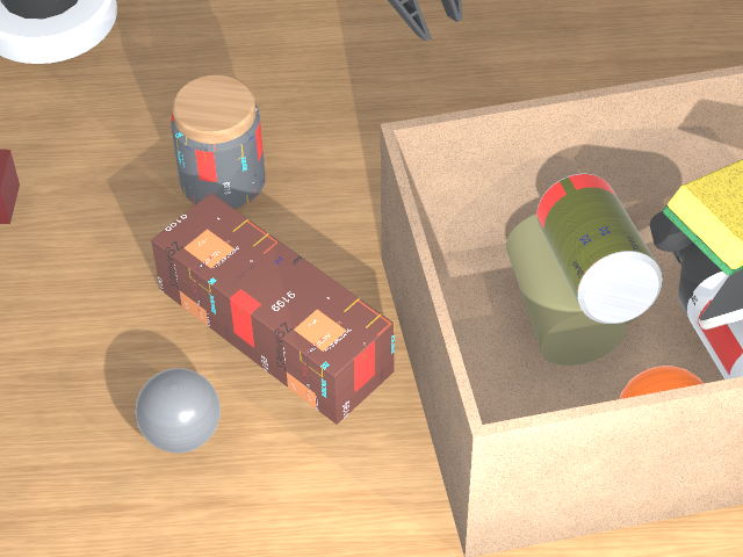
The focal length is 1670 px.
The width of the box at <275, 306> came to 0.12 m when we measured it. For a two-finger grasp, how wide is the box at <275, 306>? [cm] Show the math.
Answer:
Actual size ≈ 12.0 cm, as given
Answer: 12.0 cm
